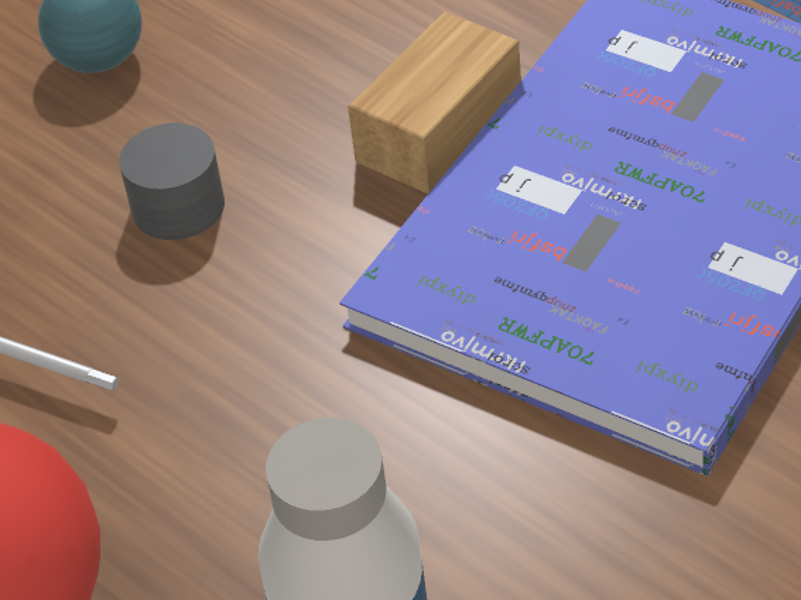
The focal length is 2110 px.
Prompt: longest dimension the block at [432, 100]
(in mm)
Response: 69

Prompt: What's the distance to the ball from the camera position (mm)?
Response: 812

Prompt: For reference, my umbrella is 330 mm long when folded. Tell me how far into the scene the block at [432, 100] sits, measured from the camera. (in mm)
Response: 779

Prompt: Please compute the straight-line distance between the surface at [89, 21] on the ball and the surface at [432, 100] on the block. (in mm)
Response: 142

